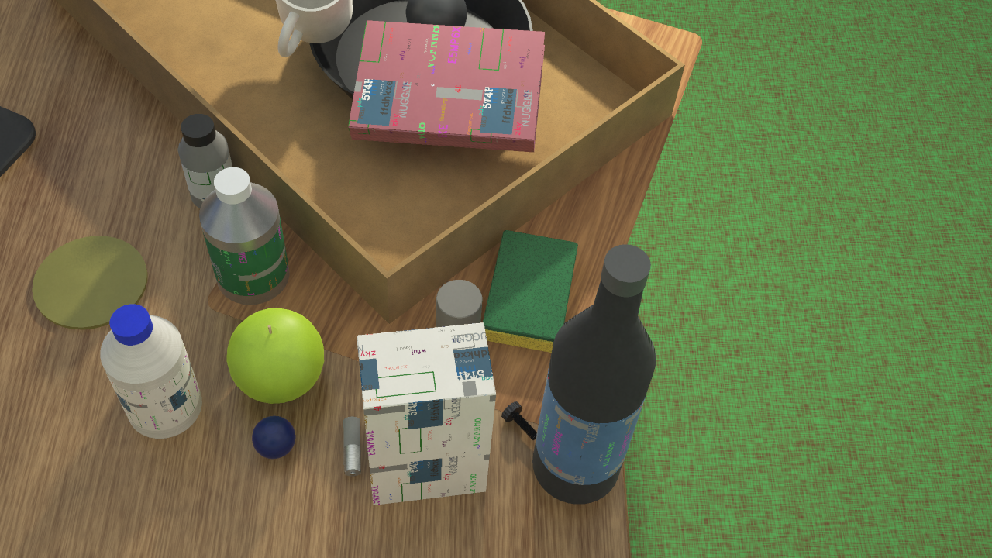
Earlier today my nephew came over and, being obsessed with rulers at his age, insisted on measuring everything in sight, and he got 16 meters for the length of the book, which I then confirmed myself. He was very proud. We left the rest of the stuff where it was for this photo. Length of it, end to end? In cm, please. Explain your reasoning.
16 meters can't be right, so I'll go by the picture.
Distance: about 110.1 cm
Edges: (357, 79), (539, 92)
Span in pixels = sqrt((539 - 357)^2 + (92 - 79)^2) = 182 px
Focal length: about 1110 px
Actual span = distance * span in pixels / focal length = 110.1 * 182 / 1110 = 18.1 cm
